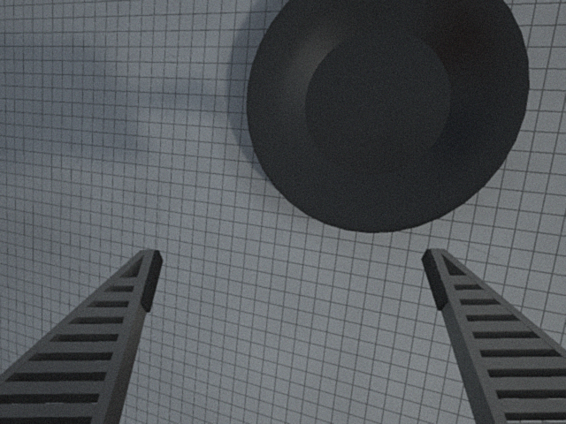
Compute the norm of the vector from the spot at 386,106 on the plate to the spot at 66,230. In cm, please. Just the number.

27.5

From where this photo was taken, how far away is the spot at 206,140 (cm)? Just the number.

25.5

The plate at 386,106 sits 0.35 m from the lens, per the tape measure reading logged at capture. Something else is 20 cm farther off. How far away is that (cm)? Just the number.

55

